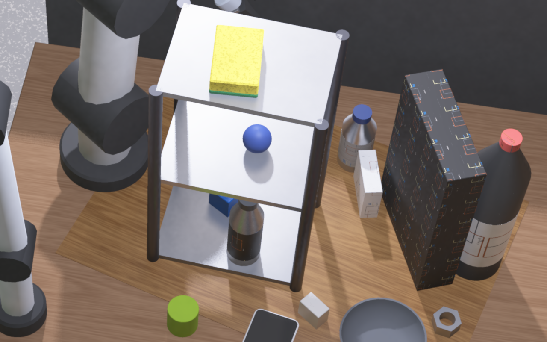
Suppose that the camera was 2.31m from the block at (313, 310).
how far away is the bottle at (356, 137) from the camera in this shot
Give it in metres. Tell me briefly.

The depth is 2.44m.

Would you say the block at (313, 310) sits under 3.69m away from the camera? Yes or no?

yes

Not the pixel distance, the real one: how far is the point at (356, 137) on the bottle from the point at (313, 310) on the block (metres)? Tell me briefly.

Straight line: 0.3m.

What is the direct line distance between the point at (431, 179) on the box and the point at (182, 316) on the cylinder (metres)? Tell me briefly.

Straight line: 0.42m.

